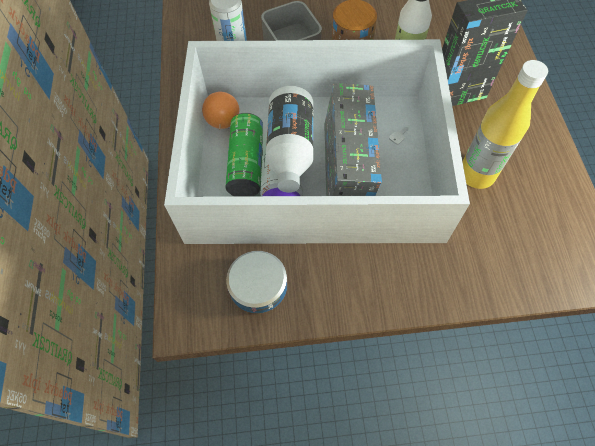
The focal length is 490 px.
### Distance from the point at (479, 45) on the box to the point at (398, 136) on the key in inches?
7.2 inches

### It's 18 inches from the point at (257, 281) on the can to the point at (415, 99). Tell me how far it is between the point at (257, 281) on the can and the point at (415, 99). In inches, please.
18 inches

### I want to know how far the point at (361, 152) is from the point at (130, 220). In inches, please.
43 inches

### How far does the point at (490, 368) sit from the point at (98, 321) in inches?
45.5 inches

